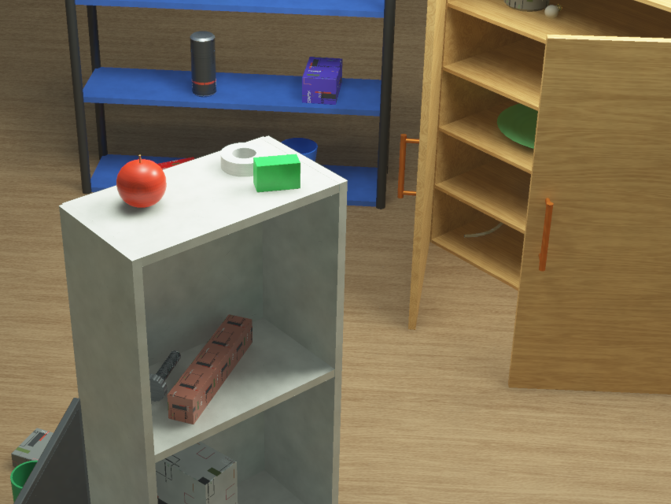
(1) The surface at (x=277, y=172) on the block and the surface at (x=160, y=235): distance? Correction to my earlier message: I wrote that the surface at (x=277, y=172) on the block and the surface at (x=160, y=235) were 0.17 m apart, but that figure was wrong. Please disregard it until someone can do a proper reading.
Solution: 0.18 m
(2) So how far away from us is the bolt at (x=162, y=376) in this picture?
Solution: 1.74 m
